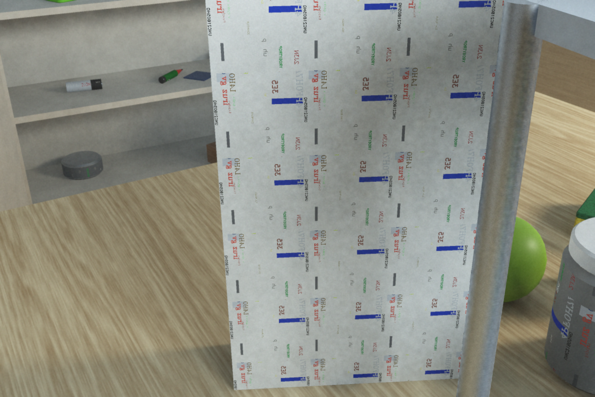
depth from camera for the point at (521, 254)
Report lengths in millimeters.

548 mm

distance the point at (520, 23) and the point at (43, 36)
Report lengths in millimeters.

1321 mm

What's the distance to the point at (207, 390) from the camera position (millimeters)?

497 mm

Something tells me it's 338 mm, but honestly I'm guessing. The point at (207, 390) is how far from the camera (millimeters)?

497 mm

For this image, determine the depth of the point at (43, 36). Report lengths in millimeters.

1422 mm

